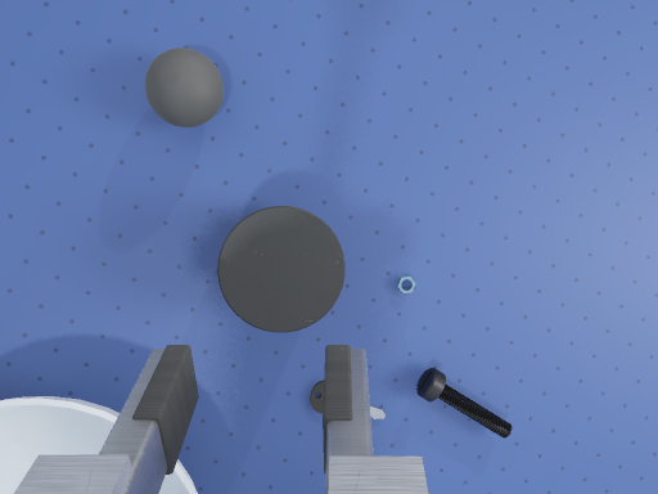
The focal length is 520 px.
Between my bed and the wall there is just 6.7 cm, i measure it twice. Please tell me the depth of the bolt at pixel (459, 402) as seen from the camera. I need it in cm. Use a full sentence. The scene depth at the bolt at pixel (459, 402) is 30.9 cm.
